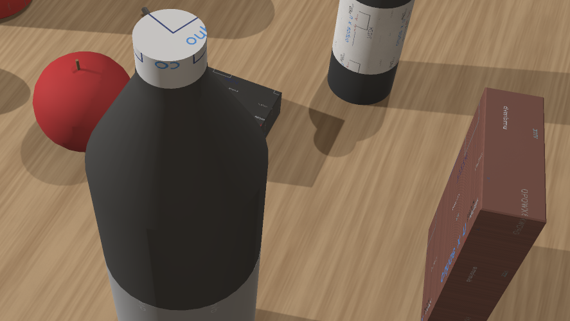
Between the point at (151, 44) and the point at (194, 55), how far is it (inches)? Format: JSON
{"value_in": 0.7}
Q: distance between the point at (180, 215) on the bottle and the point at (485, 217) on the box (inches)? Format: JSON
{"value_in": 7.5}
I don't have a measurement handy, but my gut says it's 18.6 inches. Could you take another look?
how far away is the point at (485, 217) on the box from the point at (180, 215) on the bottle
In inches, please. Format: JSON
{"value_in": 7.5}
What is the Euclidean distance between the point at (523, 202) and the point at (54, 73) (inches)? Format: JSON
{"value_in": 14.4}
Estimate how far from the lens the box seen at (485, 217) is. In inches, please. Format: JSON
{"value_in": 17.8}
